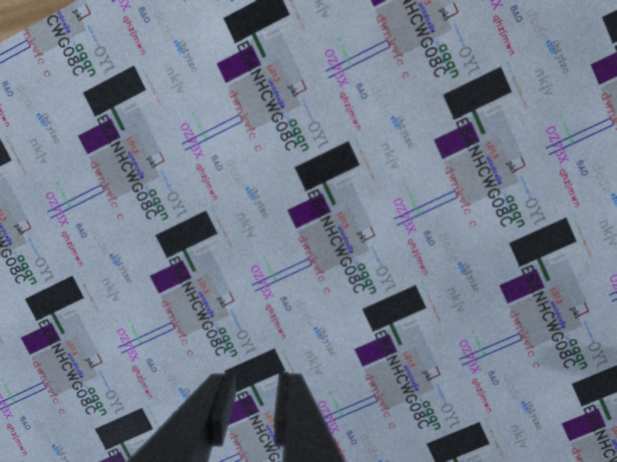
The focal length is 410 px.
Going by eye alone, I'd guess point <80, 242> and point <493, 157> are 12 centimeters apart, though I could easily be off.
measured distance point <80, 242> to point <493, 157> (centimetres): 13.4
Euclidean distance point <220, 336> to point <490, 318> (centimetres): 8.7
